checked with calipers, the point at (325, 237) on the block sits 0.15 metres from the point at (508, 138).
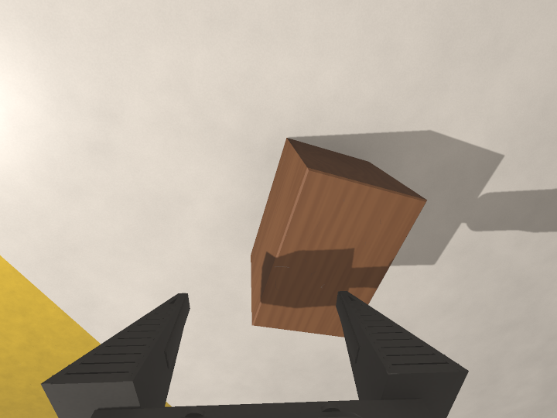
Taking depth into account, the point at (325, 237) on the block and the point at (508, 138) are 0.15 metres apart.
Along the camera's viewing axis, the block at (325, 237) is 0.11 metres out.
